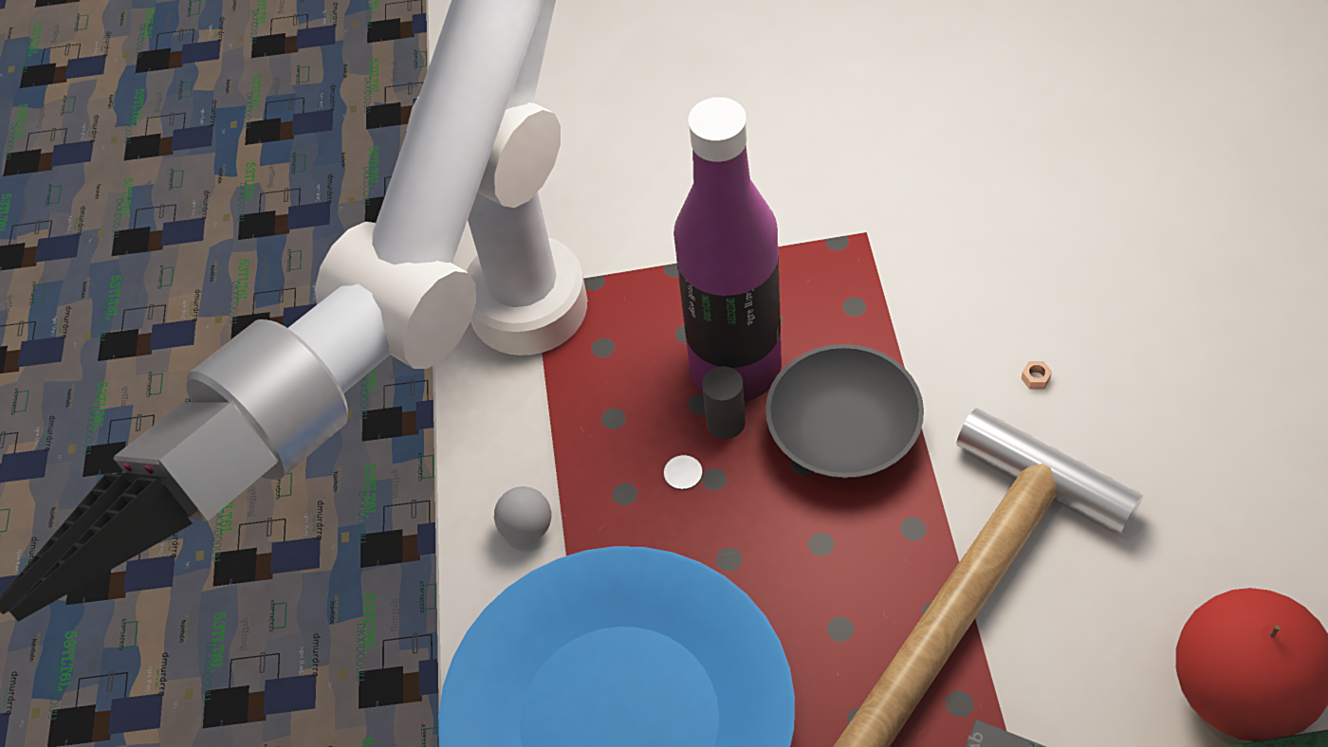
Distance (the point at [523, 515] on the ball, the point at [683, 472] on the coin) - 107 millimeters.
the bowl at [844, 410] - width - 96 millimeters.
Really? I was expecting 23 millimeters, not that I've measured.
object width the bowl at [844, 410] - 96 millimeters.
